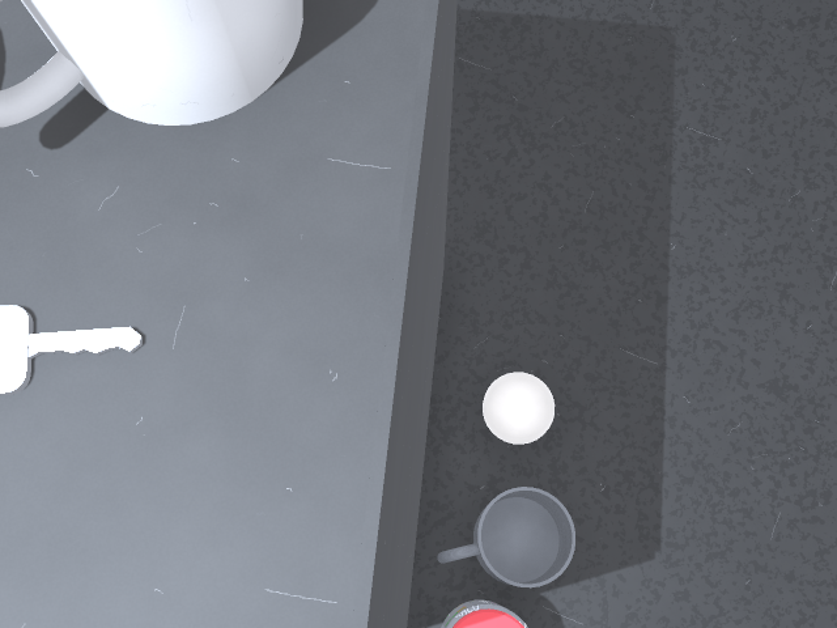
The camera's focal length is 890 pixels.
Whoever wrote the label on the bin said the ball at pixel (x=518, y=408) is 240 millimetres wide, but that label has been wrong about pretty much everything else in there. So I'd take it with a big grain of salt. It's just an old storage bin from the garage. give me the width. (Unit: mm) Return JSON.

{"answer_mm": 65}

